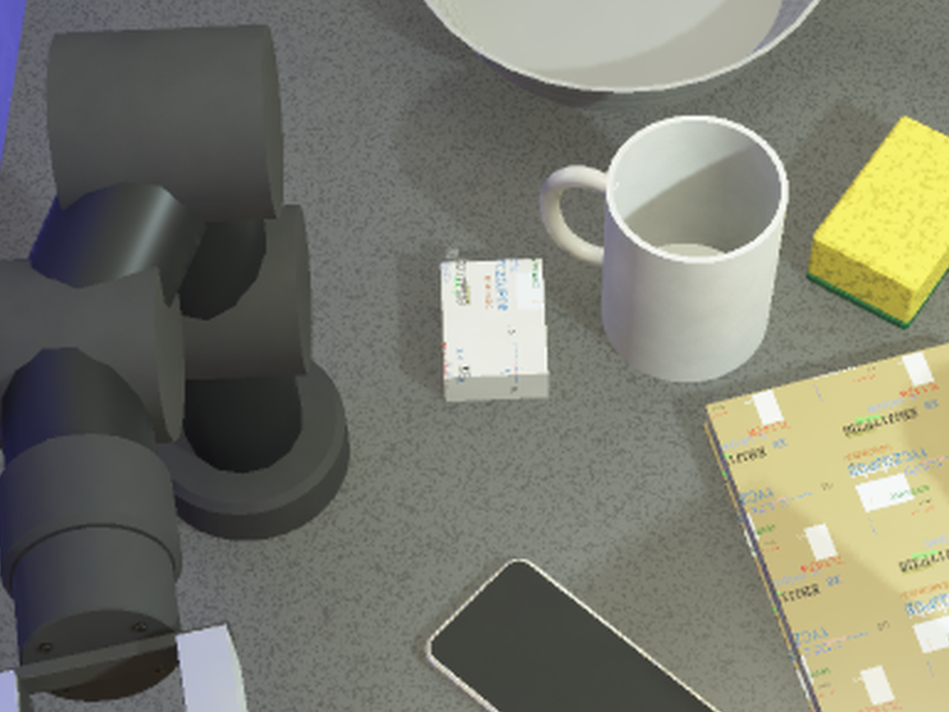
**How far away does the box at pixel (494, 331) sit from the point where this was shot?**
About 108.3 cm.

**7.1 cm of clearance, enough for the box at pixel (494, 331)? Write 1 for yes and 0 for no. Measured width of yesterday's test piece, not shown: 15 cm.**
1

